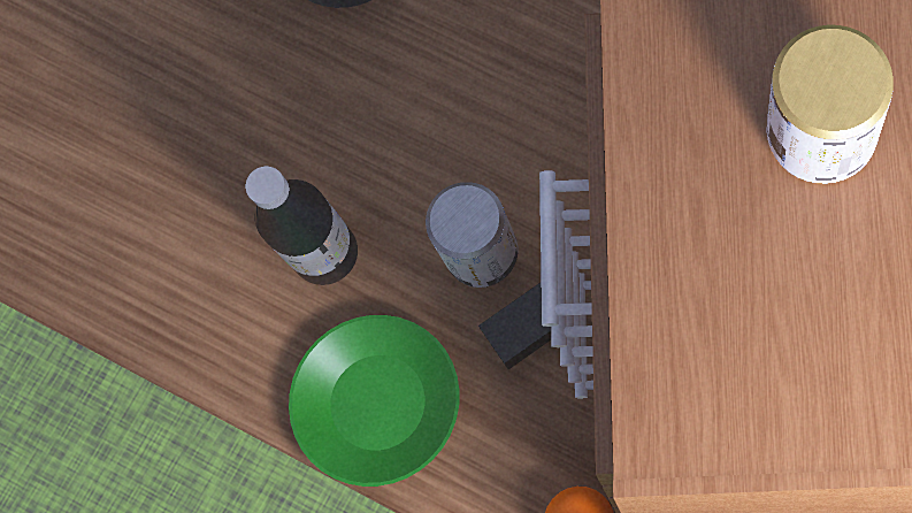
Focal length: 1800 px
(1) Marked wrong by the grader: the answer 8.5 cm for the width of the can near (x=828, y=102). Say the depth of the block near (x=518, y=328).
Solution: 155.5 cm
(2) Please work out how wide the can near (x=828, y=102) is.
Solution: 7 cm
